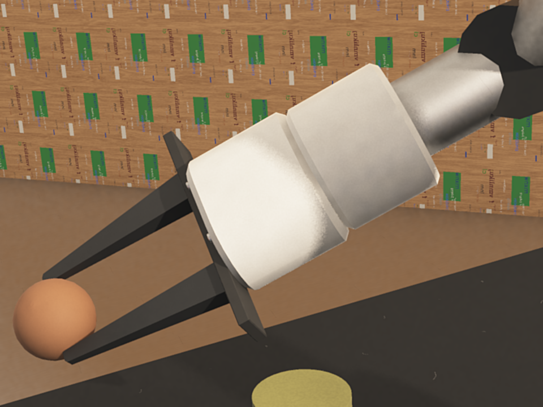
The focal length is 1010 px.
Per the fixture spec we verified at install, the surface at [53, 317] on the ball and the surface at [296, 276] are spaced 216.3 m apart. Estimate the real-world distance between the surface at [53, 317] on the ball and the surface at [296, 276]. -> About 216.3 centimeters, going by the photo. Is 216.3 m a typo?
